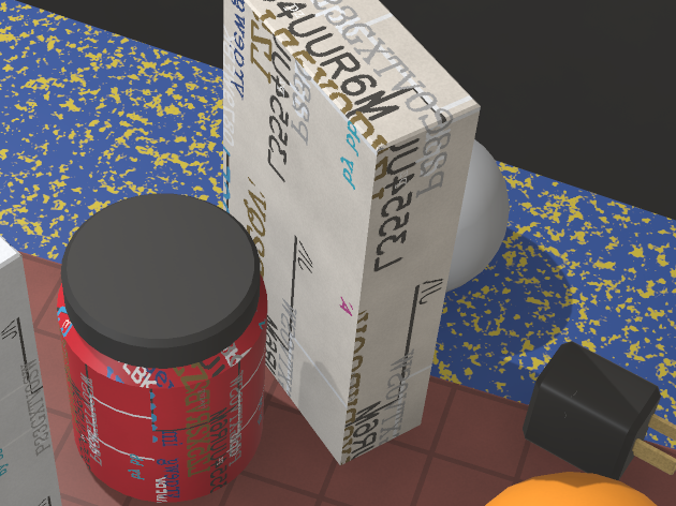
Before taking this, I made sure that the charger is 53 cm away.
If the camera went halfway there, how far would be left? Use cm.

26.5

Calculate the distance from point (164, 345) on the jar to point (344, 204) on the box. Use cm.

7

